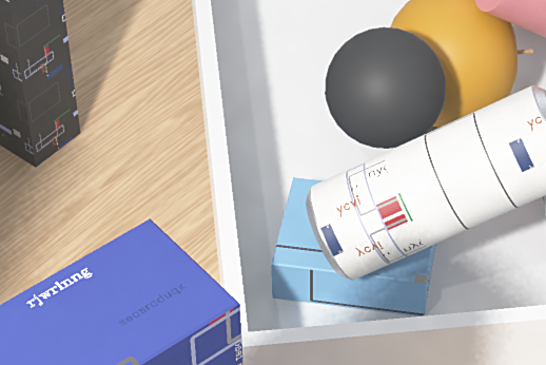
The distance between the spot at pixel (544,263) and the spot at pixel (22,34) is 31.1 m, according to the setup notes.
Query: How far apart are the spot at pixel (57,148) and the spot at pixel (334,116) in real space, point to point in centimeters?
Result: 17.8 centimetres
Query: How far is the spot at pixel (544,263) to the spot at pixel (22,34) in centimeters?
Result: 31.1 m can't be right. It looks like about 31.1 centimetres.
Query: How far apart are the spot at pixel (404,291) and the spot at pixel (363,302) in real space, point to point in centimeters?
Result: 2.5 centimetres
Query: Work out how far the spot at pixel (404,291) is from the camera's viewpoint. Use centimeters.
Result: 94.2 centimetres
